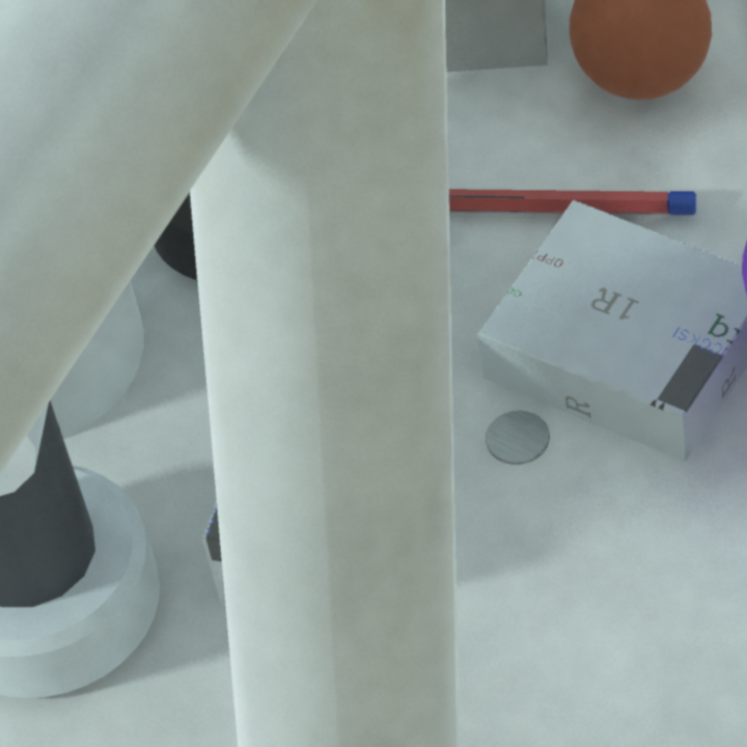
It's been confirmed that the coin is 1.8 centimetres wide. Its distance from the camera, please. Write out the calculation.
True size ≈ 1.8 cm (given)
Edges: (486, 437), (549, 437)
Size in the image = 549 − 486 = 63 px
Focal length ≈ 3070 px
Depth = focal length × true size ÷ size in the image = 3070 × 1.8 ÷ 63 = 87.7 cm
